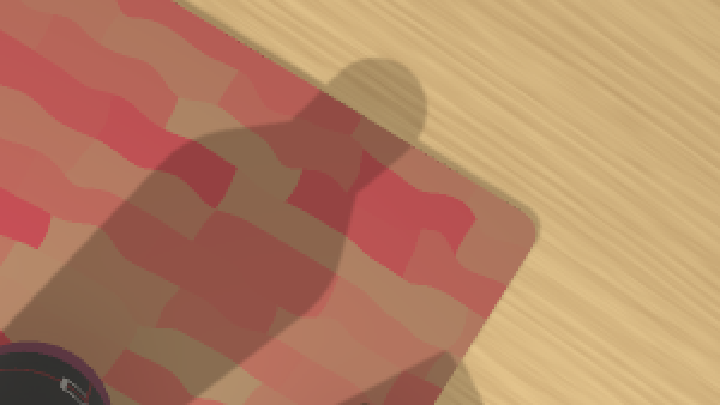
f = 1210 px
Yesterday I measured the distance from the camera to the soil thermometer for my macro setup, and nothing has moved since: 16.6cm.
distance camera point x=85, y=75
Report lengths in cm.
47.5cm

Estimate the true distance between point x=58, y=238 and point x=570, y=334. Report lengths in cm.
21.6cm

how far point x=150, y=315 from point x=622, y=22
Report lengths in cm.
22.8cm

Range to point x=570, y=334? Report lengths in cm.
52.1cm

